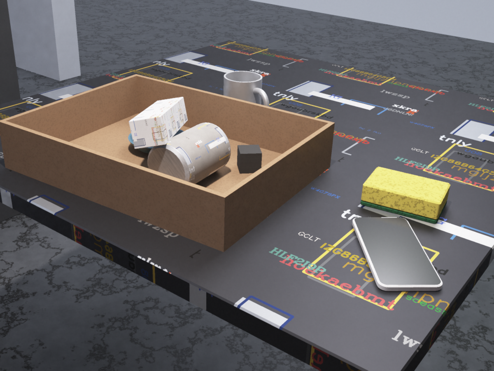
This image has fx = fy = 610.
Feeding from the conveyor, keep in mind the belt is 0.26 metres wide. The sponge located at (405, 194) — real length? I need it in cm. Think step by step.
Depth: about 84.0 cm
Edge pixels: (363, 185), (445, 204)
Size in pixels = sqrt((445 - 363)^2 + (204 - 185)^2) = 84 px
True size = depth * size in pixels / focal length = 84.0 * 84 / 610 = 11.6 cm
